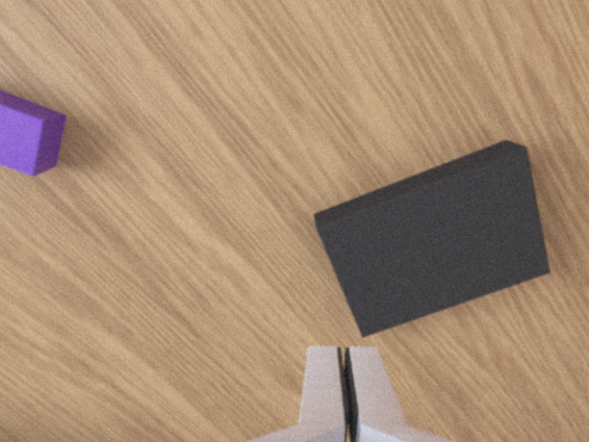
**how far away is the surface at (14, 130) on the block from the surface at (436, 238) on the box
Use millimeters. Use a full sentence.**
In the real scene, the surface at (436, 238) on the box and the surface at (14, 130) on the block are separated by 207 millimeters, point to point.

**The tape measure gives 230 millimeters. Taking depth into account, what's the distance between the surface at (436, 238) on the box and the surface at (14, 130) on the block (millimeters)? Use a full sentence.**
Taking depth into account, the surface at (436, 238) on the box and the surface at (14, 130) on the block are 230 millimeters apart.

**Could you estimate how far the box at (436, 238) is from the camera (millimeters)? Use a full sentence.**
In camera coordinates, the box at (436, 238) has a depth of 232 millimeters.

